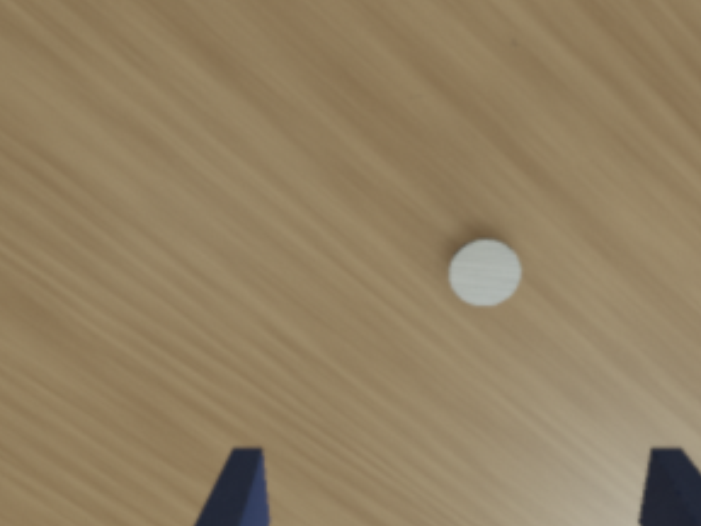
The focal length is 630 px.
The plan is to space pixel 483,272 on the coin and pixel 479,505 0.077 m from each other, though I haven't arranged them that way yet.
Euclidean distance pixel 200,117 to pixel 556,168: 0.093 m
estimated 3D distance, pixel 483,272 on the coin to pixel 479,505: 0.082 m
